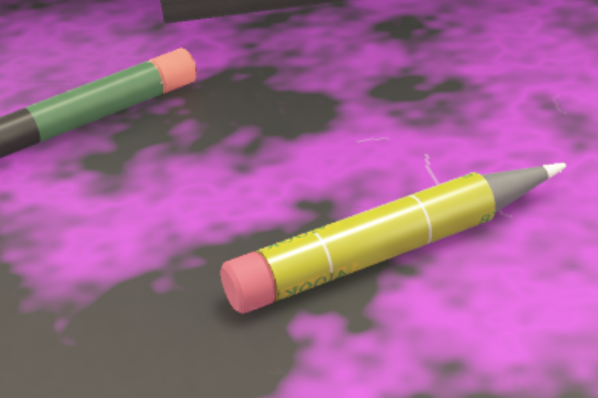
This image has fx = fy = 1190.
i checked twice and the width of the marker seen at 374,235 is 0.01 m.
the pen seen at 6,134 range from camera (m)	0.28
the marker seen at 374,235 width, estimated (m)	0.01
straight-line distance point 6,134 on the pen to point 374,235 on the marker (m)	0.1
